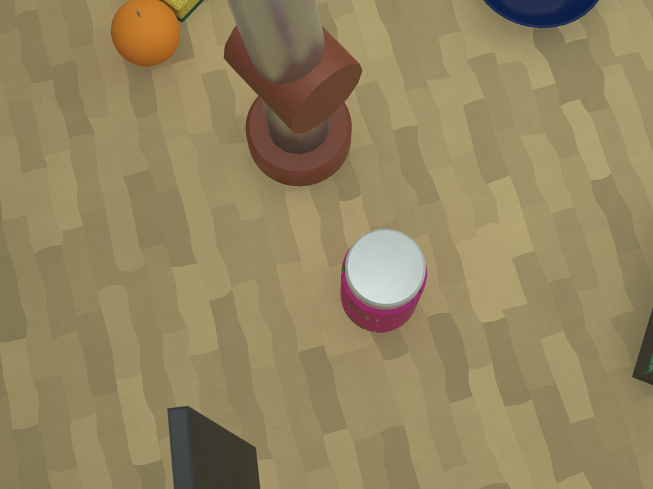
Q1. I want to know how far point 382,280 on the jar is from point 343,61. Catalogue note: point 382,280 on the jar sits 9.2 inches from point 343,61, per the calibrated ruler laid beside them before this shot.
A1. 9.2 inches.

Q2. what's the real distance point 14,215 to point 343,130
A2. 16.9 inches.

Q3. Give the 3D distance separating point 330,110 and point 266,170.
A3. 6.8 inches.

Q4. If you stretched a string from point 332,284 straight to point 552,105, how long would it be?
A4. 14.8 inches.

